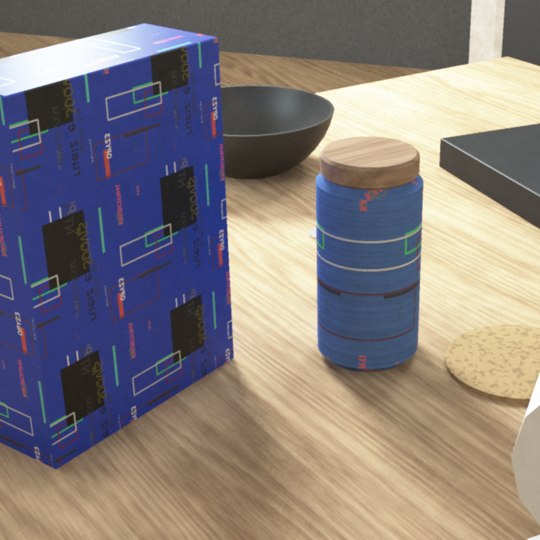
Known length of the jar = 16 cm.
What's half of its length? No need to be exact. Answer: 8 cm
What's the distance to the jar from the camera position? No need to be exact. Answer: 71 cm
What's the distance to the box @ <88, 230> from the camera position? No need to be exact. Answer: 62 cm
